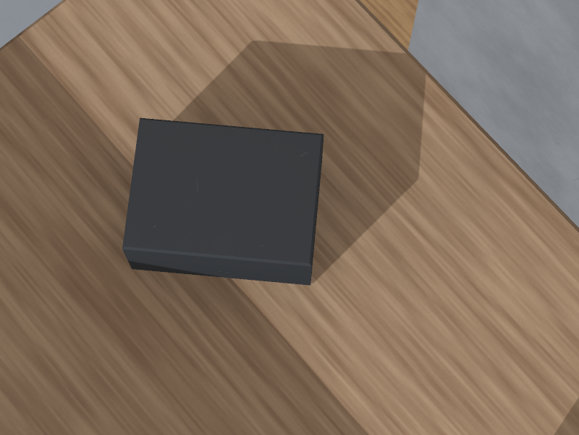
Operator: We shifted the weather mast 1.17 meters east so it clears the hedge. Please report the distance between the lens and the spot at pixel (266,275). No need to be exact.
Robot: approximately 0.46 meters
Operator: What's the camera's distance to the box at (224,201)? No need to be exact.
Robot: approximately 0.45 meters
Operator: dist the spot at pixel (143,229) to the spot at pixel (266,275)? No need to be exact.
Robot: approximately 0.05 meters
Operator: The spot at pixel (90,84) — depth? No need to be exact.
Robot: approximately 0.49 meters
